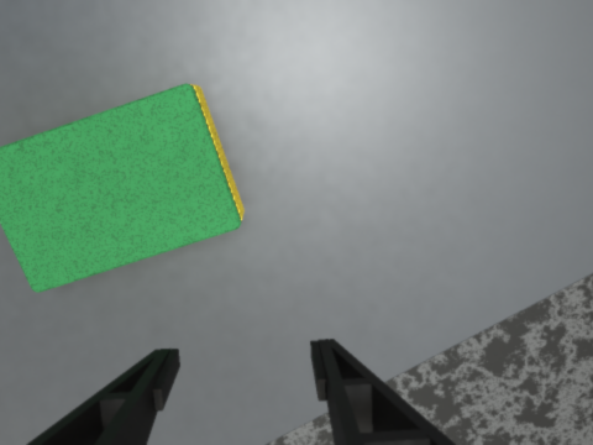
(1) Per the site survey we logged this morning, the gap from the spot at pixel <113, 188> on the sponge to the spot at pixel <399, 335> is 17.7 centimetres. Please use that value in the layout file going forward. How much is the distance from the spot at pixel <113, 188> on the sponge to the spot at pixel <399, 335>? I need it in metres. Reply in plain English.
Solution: 0.177 m
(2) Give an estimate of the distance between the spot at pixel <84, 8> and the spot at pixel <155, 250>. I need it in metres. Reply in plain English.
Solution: 0.123 m
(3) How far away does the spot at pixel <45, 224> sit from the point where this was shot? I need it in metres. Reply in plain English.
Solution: It's 0.239 m away.
